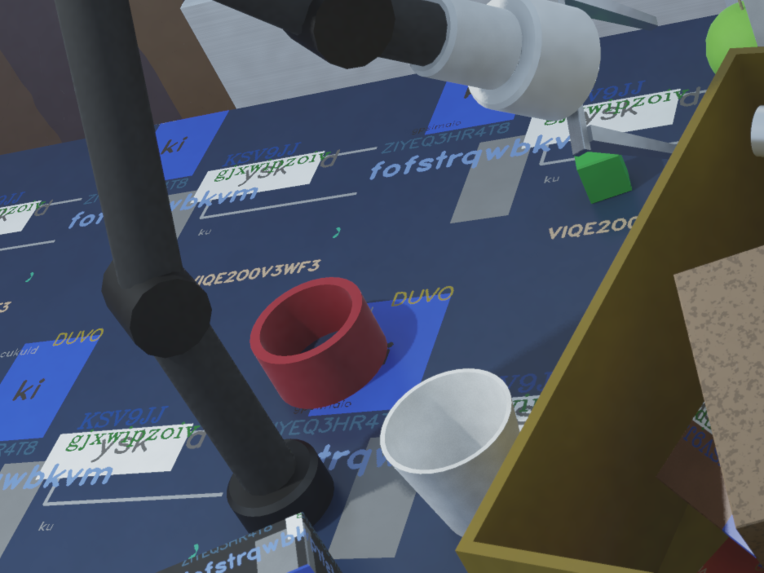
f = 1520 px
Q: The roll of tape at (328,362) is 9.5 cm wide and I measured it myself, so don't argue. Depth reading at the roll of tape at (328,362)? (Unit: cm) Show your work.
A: Real span ≈ 9.5 cm, as given
Edge pixels: (267, 374), (371, 312)
Span in pixels = √((371 − 267)² + (374 − 312)²) = 121 px
Distance from the camera = focal length × real span / span in pixels = 1520 × 9.5 / 121 = 119.3 cm
